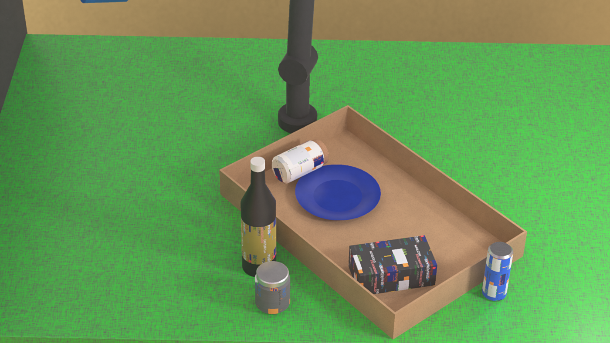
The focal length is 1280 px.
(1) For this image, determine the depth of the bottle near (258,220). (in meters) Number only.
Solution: 2.71
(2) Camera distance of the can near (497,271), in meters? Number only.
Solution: 2.71
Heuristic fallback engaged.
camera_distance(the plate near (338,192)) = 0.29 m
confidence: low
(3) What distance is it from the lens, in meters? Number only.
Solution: 3.03
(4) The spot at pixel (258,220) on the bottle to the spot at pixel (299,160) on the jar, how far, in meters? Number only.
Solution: 0.33
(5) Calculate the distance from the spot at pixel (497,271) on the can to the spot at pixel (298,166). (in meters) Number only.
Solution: 0.56
